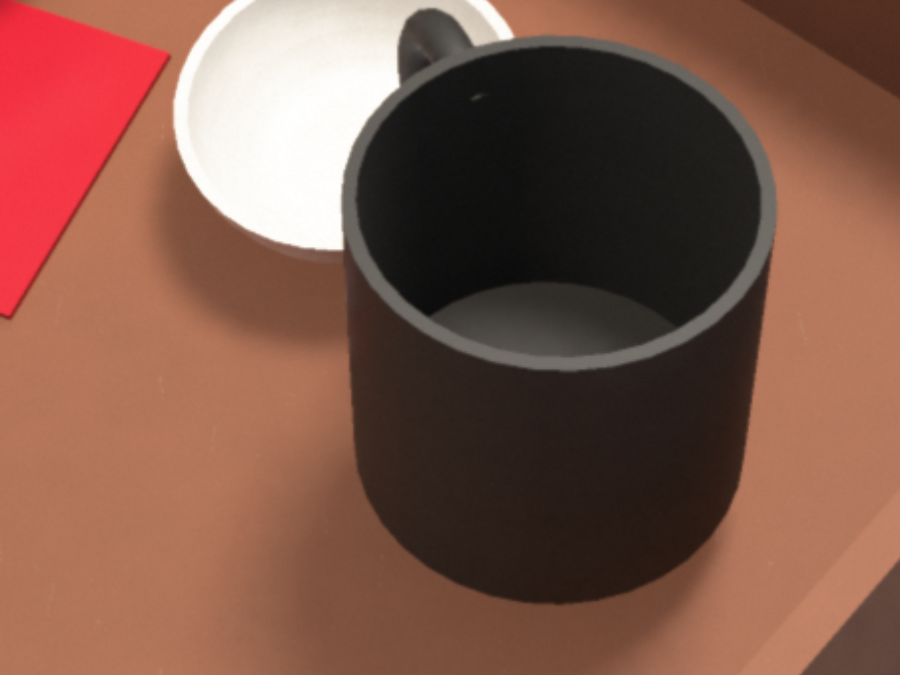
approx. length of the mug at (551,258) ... 4.6 inches
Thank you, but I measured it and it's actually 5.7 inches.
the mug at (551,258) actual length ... 5.7 inches
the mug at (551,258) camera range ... 29.4 inches
